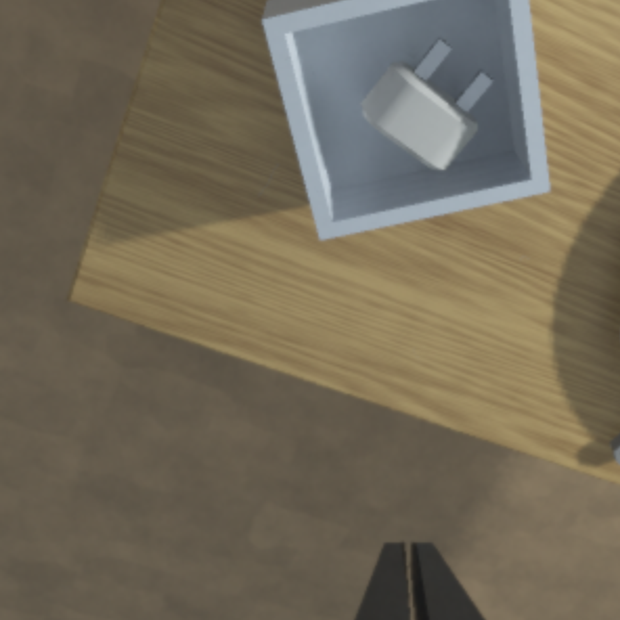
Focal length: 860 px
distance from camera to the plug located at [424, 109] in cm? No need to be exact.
34 cm
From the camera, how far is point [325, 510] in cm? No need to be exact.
135 cm
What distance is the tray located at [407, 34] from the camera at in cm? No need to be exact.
35 cm
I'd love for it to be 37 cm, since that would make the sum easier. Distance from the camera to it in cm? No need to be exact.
35 cm
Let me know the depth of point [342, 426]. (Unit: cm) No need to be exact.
126 cm
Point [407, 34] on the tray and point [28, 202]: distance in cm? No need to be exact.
83 cm
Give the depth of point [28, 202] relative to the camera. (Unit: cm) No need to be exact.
108 cm
